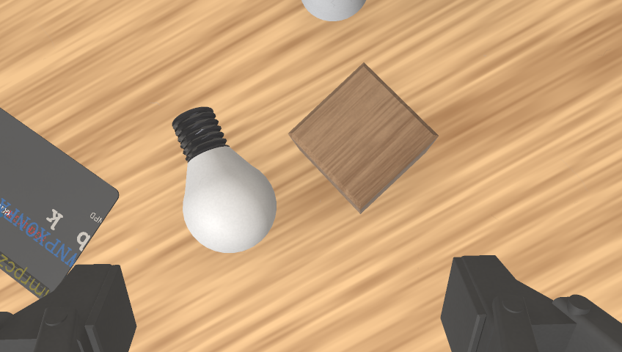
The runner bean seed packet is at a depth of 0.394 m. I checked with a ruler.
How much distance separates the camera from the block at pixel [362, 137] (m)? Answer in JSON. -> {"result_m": 0.159}
